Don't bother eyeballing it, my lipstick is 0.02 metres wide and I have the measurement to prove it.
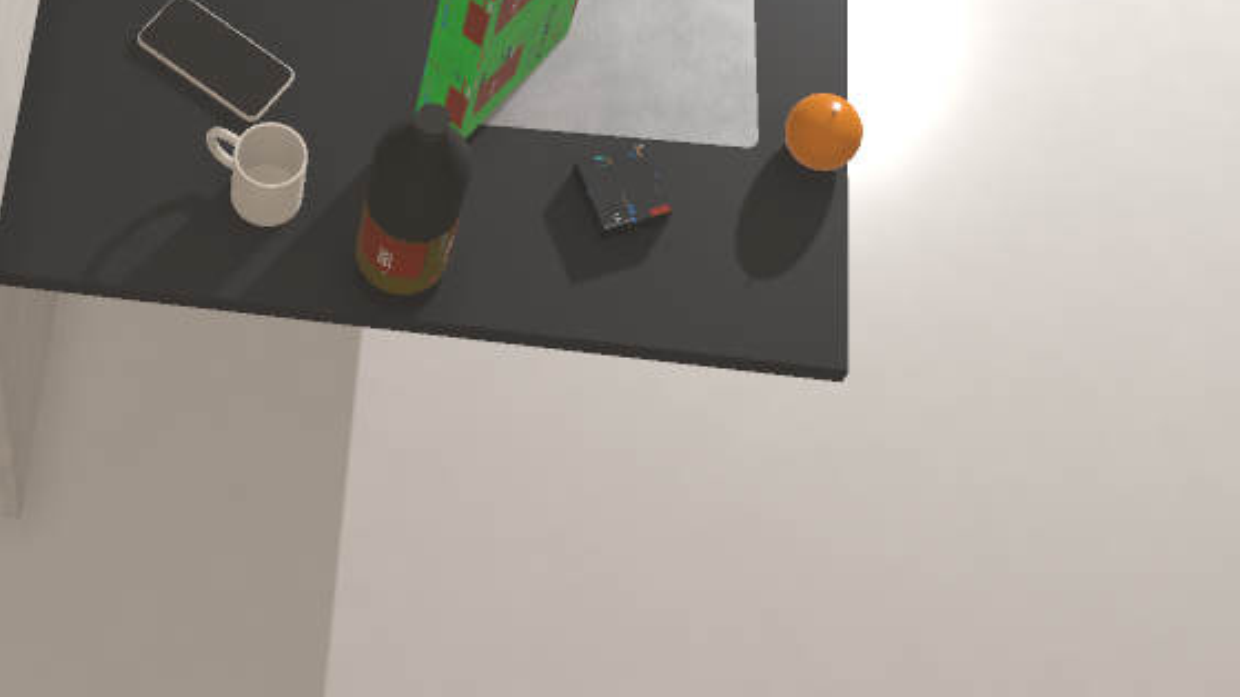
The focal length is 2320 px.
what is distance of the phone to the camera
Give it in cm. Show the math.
Physical span ≈ 7.1 cm
Edges: (196, 85), (234, 30)
Span in the image = √((234 - 196)² + (85 - 30)²) = 67 px
Distance from the camera = focal length × physical span / span in the image = 2320 × 7.1 / 67 = 245.9 cm
